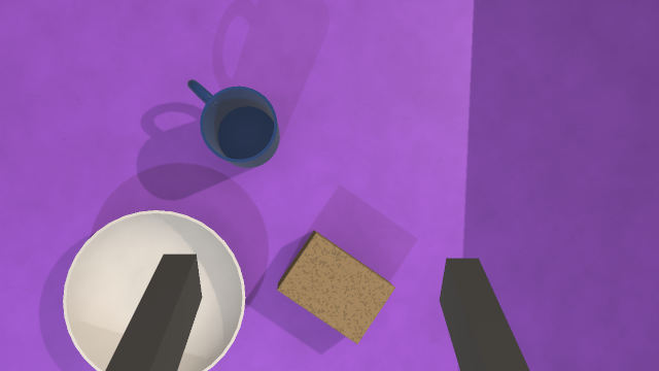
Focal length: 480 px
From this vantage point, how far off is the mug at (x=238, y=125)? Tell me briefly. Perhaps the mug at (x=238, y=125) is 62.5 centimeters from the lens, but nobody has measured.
It's about 54.1 centimeters away.
